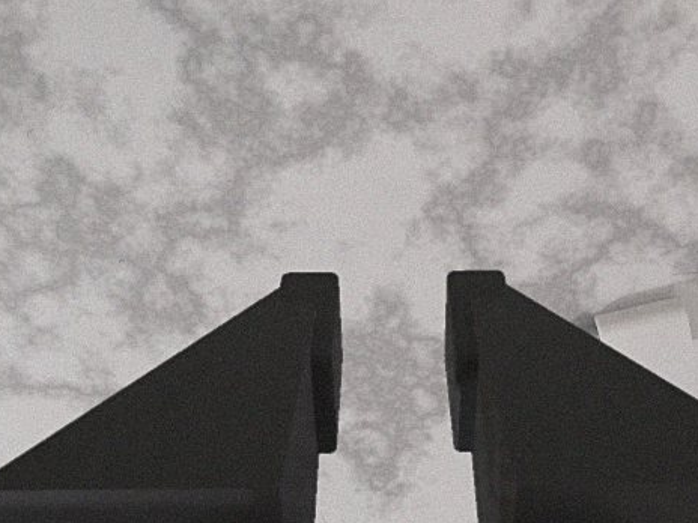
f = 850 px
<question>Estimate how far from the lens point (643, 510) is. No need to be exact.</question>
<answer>7 cm.</answer>
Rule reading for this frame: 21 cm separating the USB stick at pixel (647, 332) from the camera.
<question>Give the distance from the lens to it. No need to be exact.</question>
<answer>21 cm.</answer>
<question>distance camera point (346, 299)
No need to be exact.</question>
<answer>22 cm.</answer>
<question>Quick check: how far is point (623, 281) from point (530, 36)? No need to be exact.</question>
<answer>7 cm.</answer>
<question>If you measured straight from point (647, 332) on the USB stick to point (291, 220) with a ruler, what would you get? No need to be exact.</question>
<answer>9 cm.</answer>
